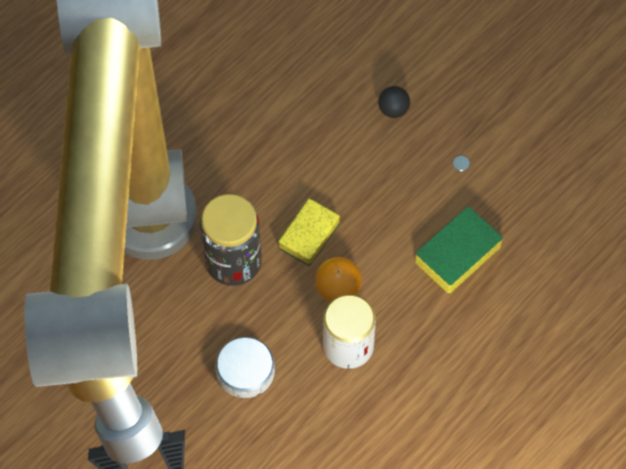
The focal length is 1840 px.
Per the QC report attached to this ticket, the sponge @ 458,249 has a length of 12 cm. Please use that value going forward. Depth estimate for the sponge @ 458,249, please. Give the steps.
Physical span ≈ 12.0 cm (from the question)
Edges: (429, 275), (487, 223)
Apparent span = sqrt((487 - 429)^2 + (275 - 223)^2) = 78 px
Depth = focal length * physical span / apparent span = 1840 * 12.0 / 78 = 283.1 cm
